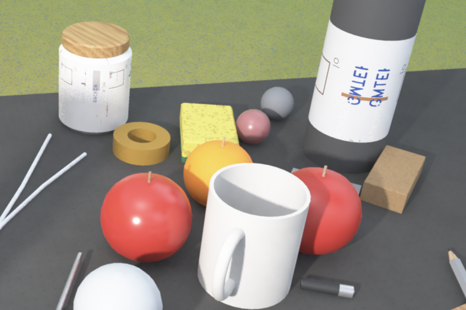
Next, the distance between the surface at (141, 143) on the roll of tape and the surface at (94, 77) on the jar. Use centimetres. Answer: ~8.8 cm
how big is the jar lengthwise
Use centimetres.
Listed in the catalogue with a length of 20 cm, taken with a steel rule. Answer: 20 cm
